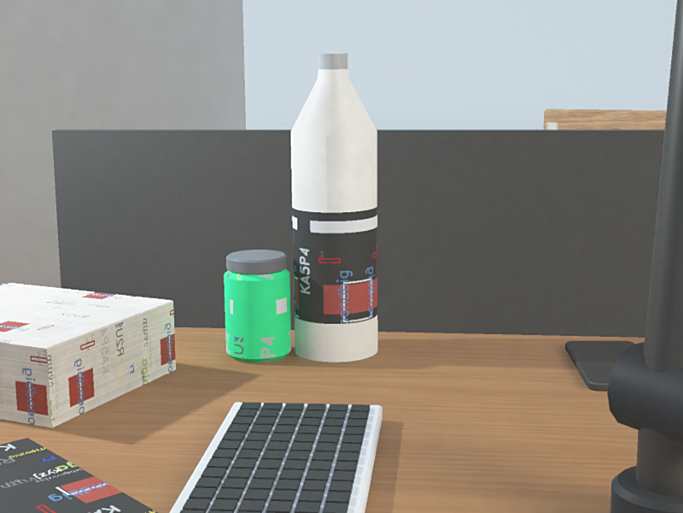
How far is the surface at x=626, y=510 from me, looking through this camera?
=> 73 cm.
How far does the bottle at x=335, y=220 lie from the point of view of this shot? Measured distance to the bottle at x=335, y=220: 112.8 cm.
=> 112.8 cm.
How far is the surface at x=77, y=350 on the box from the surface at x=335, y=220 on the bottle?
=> 29 cm.
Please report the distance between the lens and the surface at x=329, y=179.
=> 112.1 cm.
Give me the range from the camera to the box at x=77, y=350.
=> 98.9 cm.
